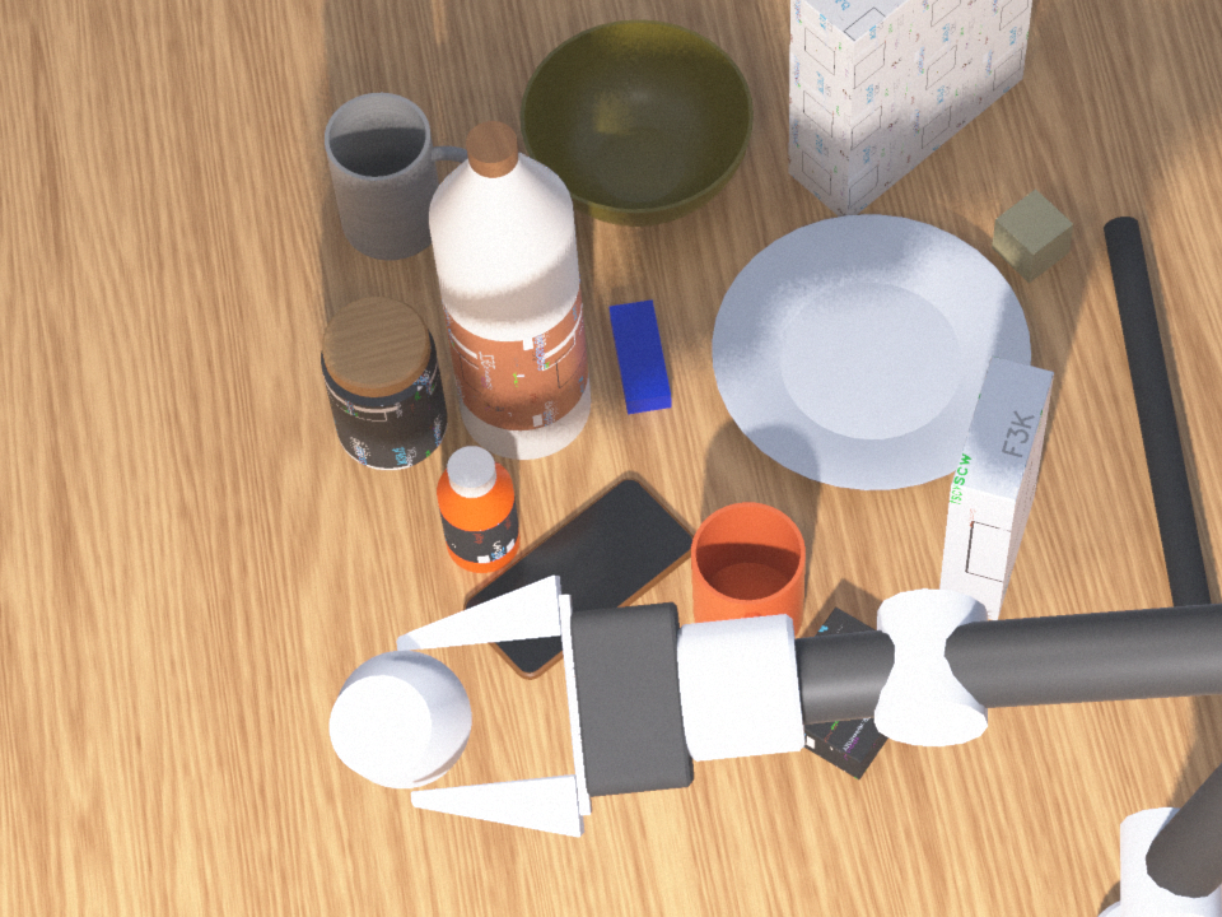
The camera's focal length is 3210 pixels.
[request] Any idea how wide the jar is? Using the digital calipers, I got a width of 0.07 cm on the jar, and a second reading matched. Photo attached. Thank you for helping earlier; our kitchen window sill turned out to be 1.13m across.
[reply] Roughly 0.07m. The 0.07 cm figure must have the wrong number or unit.
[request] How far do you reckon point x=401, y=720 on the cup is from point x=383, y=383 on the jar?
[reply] approx. 0.45m
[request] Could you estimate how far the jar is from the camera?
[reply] approx. 2.04m
